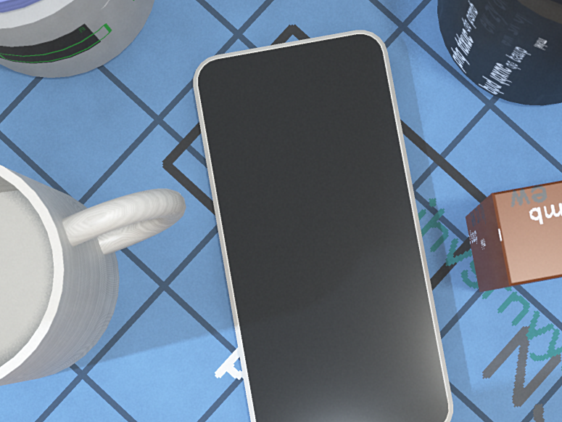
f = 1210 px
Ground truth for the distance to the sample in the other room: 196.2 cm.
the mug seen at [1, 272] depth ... 47.3 cm
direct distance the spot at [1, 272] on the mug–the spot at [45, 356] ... 7.8 cm
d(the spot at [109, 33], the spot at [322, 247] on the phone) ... 11.2 cm
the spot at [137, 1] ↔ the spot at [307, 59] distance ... 6.8 cm
